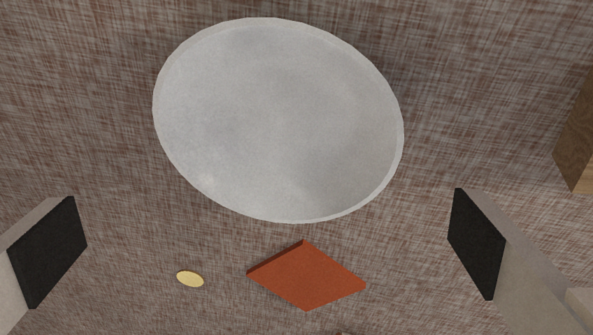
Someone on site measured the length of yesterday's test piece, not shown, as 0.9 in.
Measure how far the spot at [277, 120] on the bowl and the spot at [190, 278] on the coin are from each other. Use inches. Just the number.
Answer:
7.3
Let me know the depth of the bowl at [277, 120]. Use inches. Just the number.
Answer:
8
